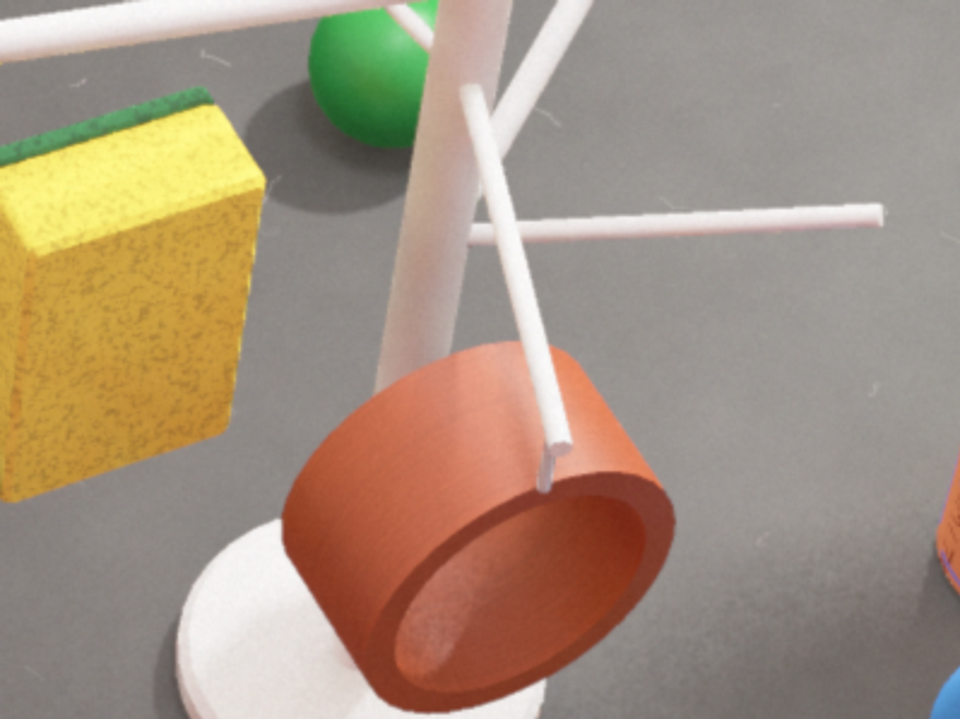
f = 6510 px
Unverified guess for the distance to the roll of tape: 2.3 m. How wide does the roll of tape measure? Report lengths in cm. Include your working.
Depth ≈ 171.6 cm
Endpoints: (331, 623), (621, 430)
Size in pixels = √((621 − 331)² + (623 − 430)²) = 348 px
Actual size = depth × size in pixels ÷ focal length = 171.6 × 348 ÷ 6510 = 9.2 cm
